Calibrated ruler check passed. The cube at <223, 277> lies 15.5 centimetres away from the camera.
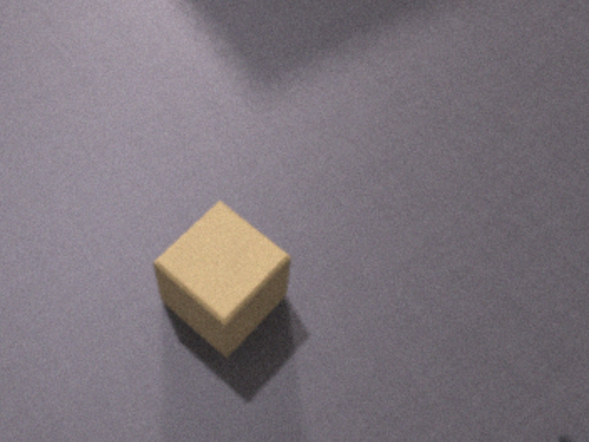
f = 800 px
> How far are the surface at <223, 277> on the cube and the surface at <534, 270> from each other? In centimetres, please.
Approx. 7.2 centimetres
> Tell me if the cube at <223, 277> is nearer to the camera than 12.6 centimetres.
No
